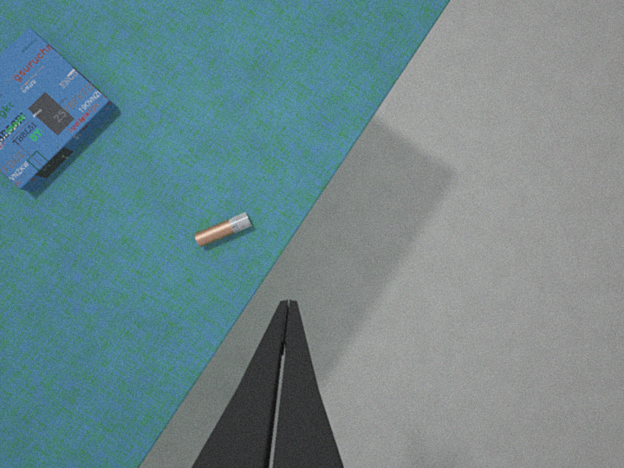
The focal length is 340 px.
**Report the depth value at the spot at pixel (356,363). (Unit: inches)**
around 41.2 in

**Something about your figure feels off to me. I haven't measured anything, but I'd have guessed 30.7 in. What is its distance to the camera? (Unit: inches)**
around 41.2 in

